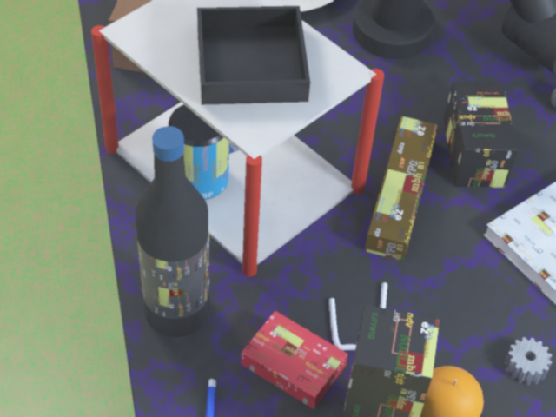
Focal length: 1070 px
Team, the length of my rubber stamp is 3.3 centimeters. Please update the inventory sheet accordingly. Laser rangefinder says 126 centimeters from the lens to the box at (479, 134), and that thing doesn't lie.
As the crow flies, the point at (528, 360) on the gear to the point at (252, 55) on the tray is 44 centimeters.
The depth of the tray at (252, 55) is 114 centimeters.
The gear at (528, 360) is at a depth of 113 centimeters.
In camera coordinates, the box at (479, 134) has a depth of 126 centimeters.
